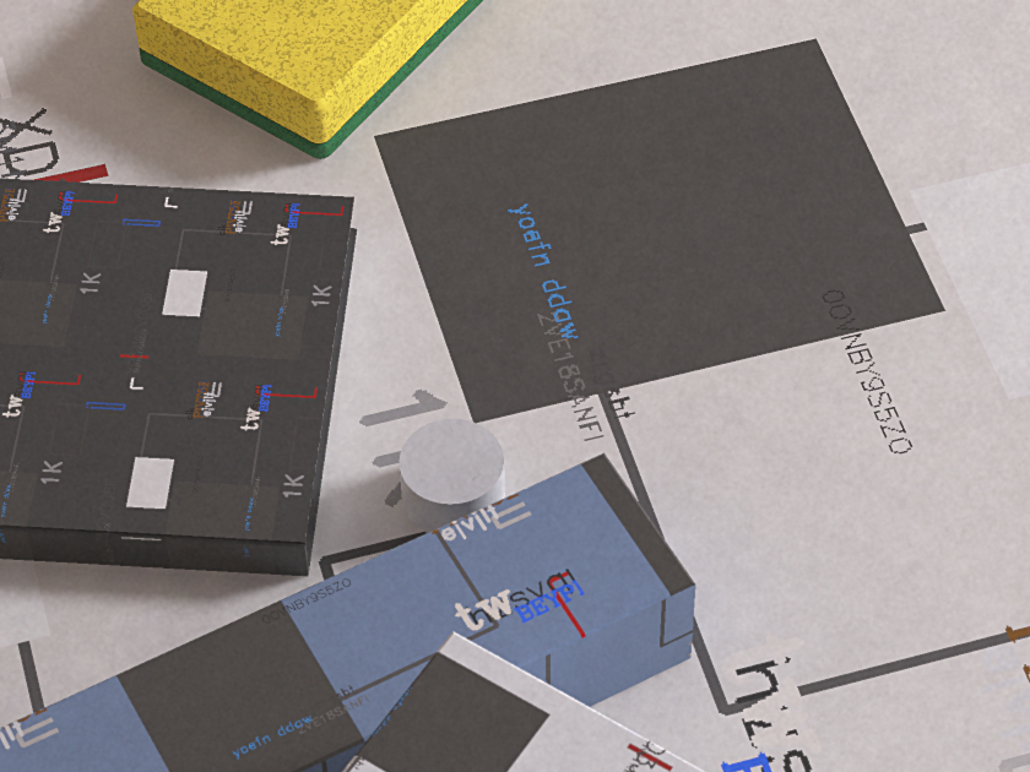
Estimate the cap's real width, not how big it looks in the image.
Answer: 2.9 centimeters
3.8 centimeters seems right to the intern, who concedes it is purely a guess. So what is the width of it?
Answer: 2.9 centimeters
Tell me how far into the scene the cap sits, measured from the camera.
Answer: 79.9 centimeters
